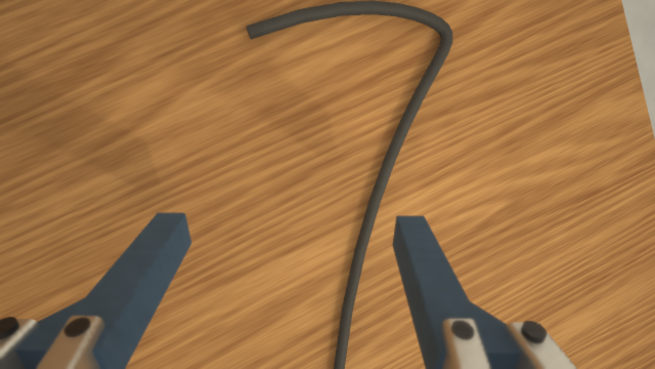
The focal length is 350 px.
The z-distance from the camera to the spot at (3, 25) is 11.8 cm.
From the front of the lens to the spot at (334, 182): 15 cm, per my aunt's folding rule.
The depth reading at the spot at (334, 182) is 15 cm.
